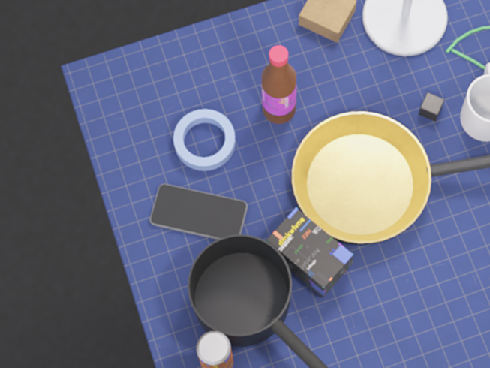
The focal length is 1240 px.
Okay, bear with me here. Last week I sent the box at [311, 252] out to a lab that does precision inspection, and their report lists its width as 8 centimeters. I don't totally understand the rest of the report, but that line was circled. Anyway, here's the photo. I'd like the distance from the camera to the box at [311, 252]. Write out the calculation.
True span ≈ 8.0 cm (your figure)
Edge pixels: (292, 272), (326, 232)
Apparent span = √((326 - 292)² + (272 - 232)²) = 52 px
Depth = focal length × true span / apparent span = 1240 × 8.0 / 52 = 190.8 cm
